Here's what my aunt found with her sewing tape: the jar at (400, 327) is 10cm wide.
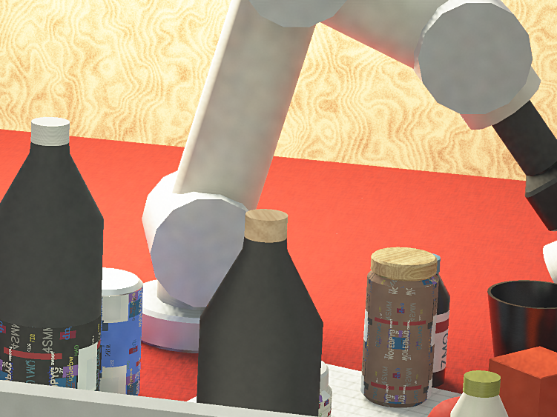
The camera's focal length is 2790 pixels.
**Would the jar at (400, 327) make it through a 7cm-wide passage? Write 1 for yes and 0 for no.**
0

